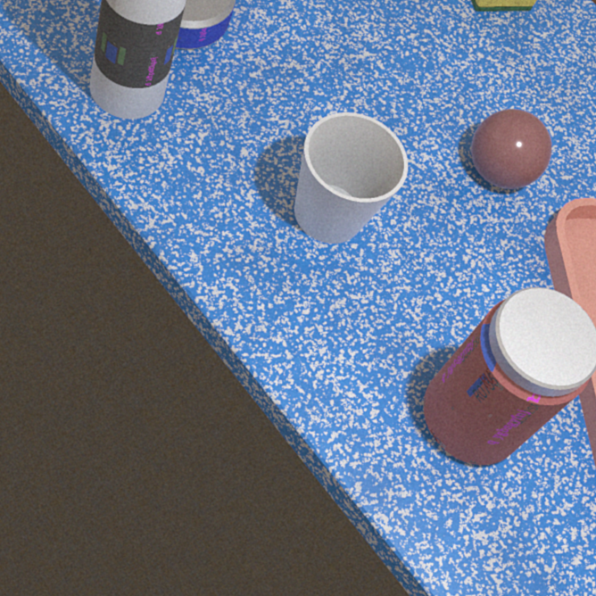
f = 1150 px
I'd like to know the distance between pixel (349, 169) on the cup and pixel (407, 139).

That's roughly 0.088 m.

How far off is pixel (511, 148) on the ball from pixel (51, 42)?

About 0.383 m, straight-line.

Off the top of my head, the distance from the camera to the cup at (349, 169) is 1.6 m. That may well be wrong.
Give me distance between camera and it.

0.909 m.

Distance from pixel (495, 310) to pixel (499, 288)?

Estimated: 0.165 m.

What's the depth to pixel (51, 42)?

Roughly 0.93 m.

